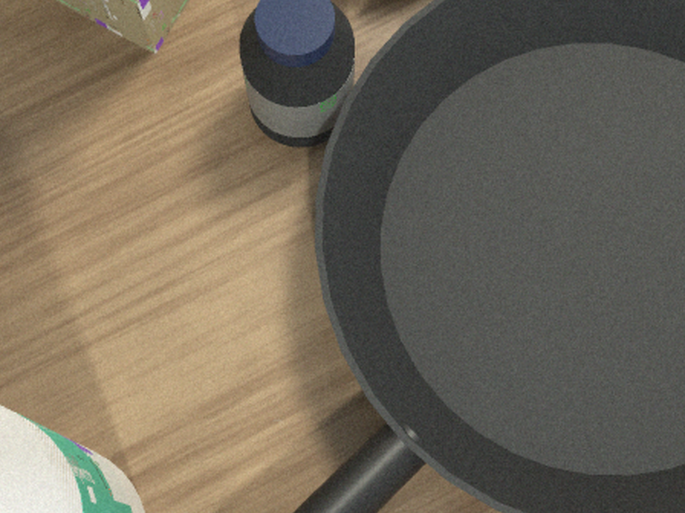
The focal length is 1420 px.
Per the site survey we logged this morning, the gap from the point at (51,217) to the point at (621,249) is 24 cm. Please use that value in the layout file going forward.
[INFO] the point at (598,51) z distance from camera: 61 cm.
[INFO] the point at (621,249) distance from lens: 59 cm.
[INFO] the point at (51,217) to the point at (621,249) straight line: 24 cm.
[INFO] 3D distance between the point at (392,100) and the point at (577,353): 13 cm.
